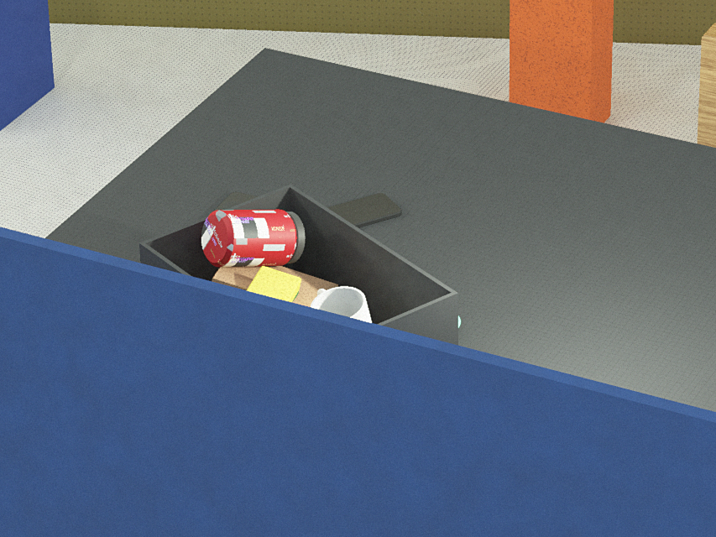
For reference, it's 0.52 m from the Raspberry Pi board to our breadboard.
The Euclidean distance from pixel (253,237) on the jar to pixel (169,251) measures 0.13 m.
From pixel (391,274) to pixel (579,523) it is 0.7 m.
